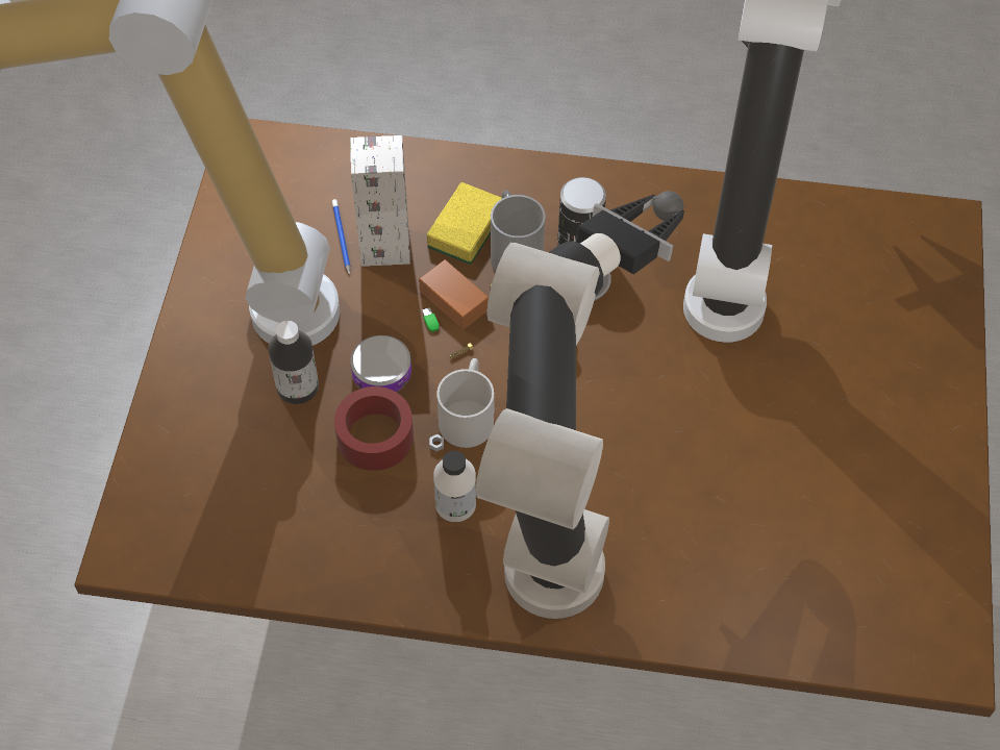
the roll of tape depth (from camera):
2.22 meters
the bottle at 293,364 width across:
0.06 meters
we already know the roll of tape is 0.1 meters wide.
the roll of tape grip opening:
0.1 meters
